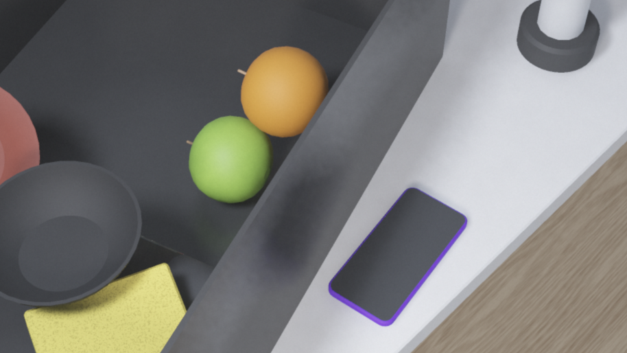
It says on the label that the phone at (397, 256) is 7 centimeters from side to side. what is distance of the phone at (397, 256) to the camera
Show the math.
Actual span: about 7.0 cm (given)
Edges: (369, 233), (427, 277)
Span in pixels = sqrt((427 - 369)^2 + (277 - 233)^2) = 73 px
Focal length: about 1170 px
Distance = focal length * actual span / span in pixels = 1170 * 7.0 / 73 = 112.2 cm
